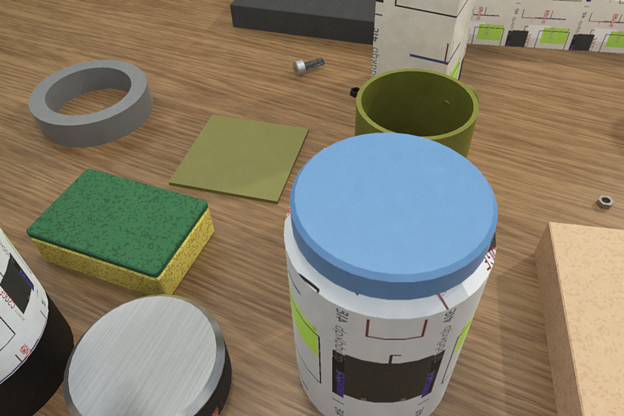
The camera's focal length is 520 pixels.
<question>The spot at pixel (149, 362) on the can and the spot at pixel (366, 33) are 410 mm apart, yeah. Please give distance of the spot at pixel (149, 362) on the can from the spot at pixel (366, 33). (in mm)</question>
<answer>410</answer>
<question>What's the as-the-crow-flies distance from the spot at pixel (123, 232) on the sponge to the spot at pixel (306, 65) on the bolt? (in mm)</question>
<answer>263</answer>
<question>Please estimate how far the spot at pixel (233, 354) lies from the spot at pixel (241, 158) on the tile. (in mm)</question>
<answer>175</answer>
